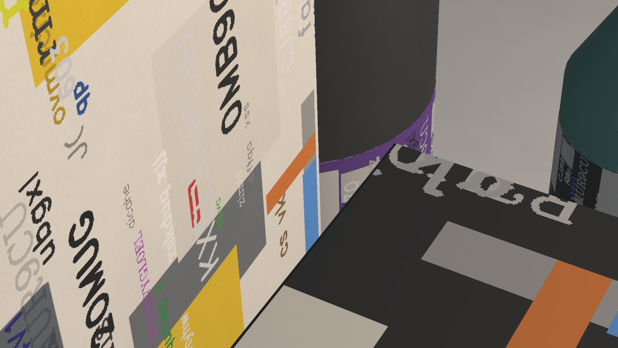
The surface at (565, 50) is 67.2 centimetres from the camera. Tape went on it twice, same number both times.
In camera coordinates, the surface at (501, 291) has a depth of 15.8 centimetres.
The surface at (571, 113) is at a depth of 44 centimetres.
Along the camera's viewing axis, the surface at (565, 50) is 67.2 centimetres out.
